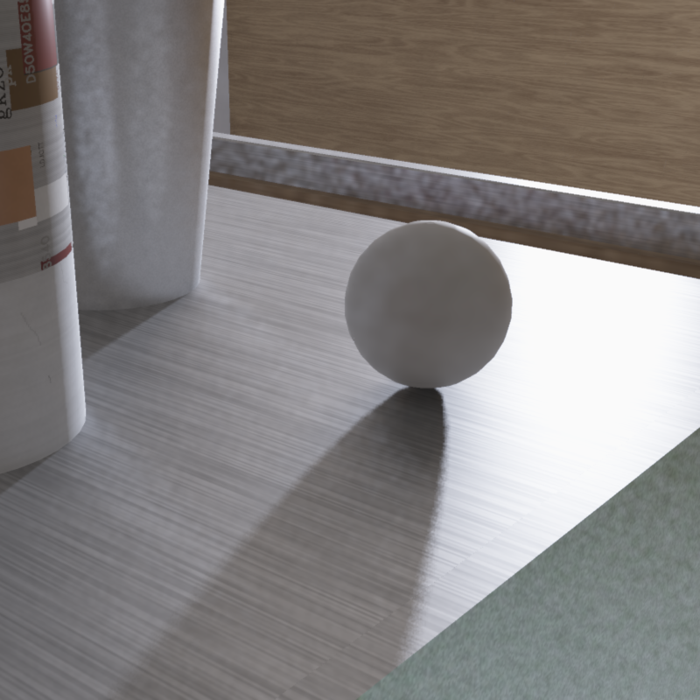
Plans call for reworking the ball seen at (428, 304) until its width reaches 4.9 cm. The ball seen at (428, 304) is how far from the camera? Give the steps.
True size: about 3.8 cm
Opposite edges: (345, 304), (512, 304)
Apparent size = 512 - 345 = 167 px
Focal length: about 1190 px
Depth = focal length * true size / apparent size = 1190 * 3.8 / 167 = 27.1 cm
